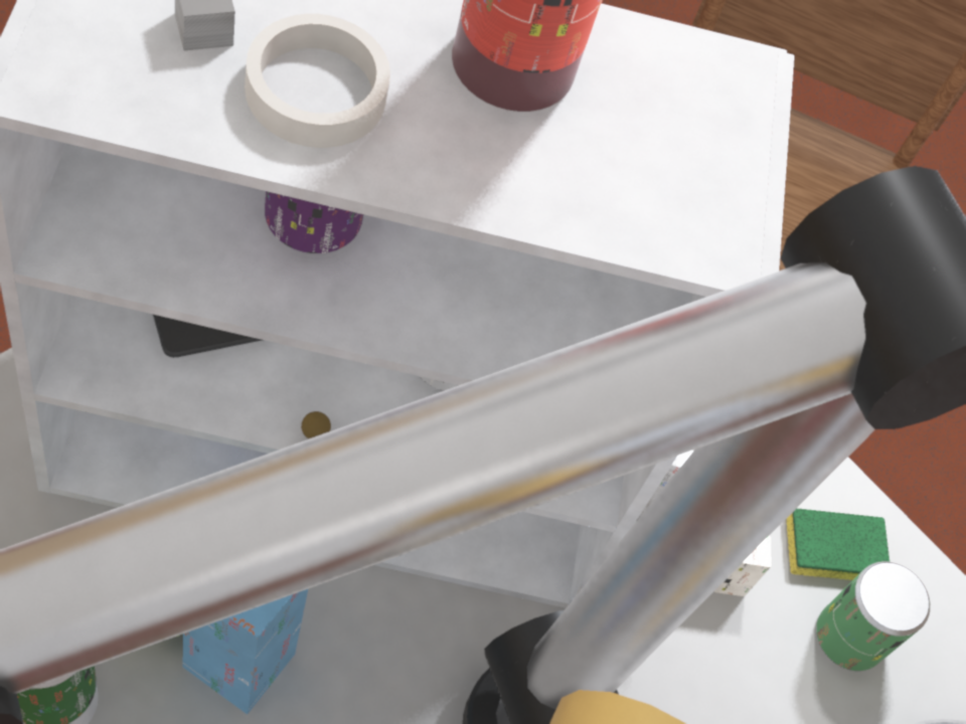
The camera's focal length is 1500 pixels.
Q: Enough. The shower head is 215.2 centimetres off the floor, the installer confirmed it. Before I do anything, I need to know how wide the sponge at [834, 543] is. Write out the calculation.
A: Distance ≈ 152.3 cm
Endpoints: (834, 577), (840, 513)
Size in pixels = √((840 - 834)² + (577 - 513)²) = 64 px
Actual size = distance · size in pixels / focal length = 152.3 · 64 / 1500 = 6.5 cm
